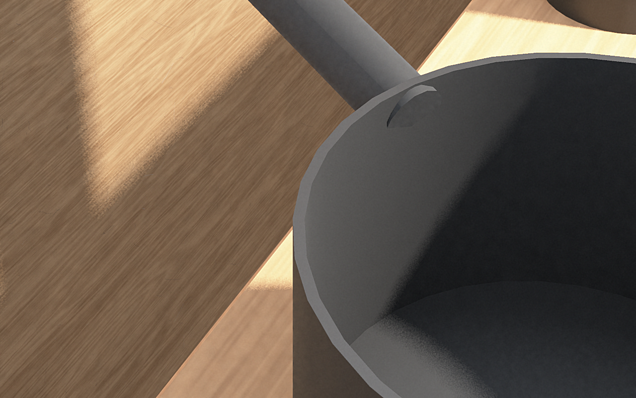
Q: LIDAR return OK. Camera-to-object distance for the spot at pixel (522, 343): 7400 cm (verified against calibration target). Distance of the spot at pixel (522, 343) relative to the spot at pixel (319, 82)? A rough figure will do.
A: 80 cm.
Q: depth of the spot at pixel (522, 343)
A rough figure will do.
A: About 40 cm, going by the photo. Is 7400 cm a typo?
